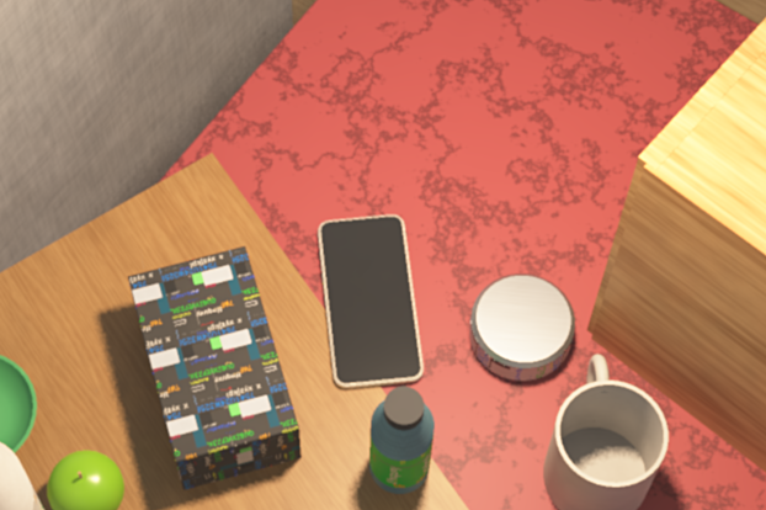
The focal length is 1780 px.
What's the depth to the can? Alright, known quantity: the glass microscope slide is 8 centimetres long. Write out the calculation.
True size ≈ 8.5 cm
Endpoints: (469, 327), (574, 327)
Size in pixels = 574 − 469 = 105 px
Distance = focal length × true size / size in pixels = 1780 × 8.5 / 105 = 144.1 cm
